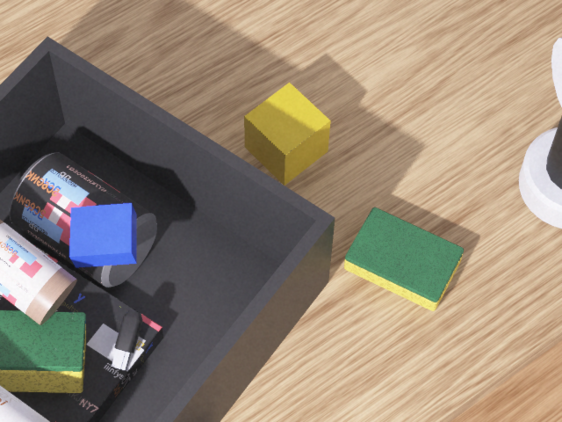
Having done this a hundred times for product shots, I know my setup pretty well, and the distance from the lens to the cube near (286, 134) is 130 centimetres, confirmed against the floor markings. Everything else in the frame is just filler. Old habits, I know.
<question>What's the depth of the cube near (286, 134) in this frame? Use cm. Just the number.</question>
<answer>130</answer>
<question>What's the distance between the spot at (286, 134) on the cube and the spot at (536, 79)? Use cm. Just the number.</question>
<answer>27</answer>
